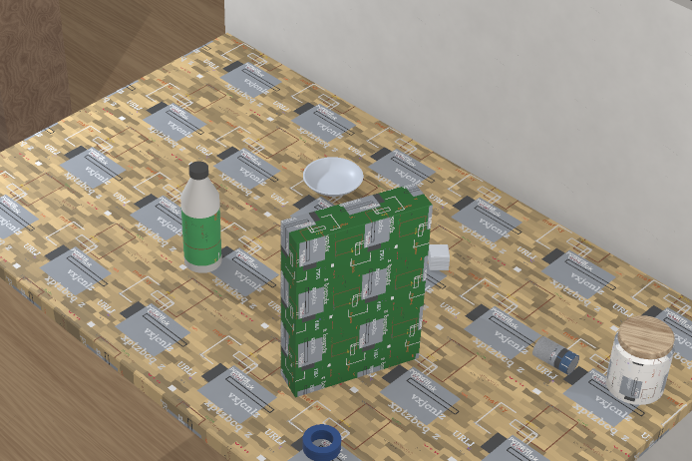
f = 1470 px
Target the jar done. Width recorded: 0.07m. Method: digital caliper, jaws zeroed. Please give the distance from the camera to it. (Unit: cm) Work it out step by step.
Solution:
Real size ≈ 7.0 cm (given)
Edge pixels: (611, 353), (669, 366)
Size in the image = √((669 − 611)² + (366 − 353)²) = 59 px
Distance = focal length × real size / size in the image = 1470 × 7.0 / 59 = 174.4 cm
